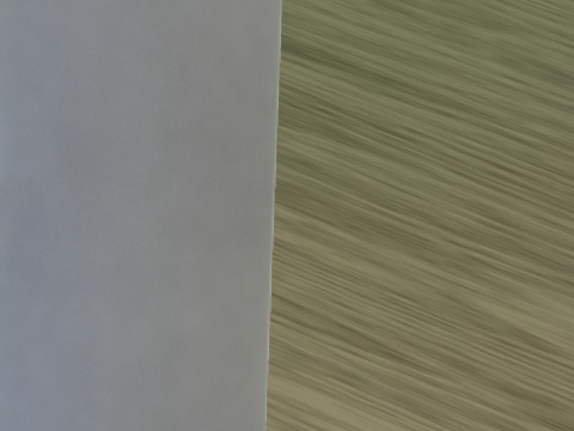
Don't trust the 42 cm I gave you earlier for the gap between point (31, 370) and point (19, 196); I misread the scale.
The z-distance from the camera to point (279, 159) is 371 cm.
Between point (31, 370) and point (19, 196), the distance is 4.8 cm.
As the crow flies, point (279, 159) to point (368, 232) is 15.2 cm.
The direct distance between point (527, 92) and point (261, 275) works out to 267.2 cm.
